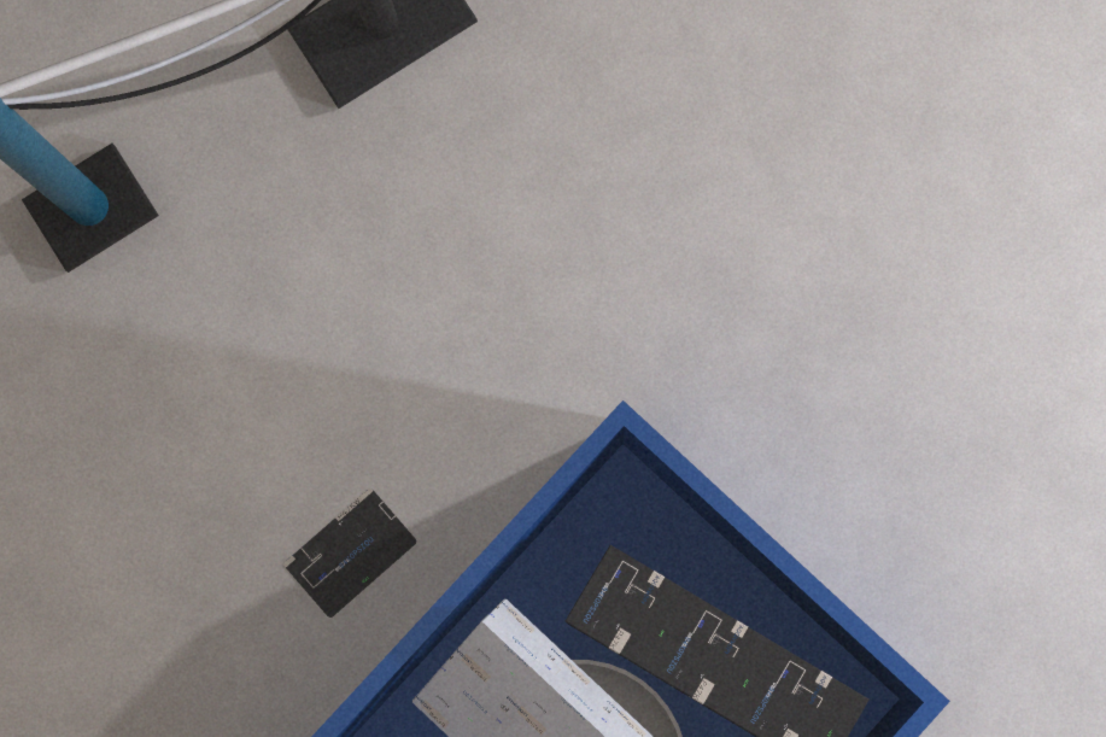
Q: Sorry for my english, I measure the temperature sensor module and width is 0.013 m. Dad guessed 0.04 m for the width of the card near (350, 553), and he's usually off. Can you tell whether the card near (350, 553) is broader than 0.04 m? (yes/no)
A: yes
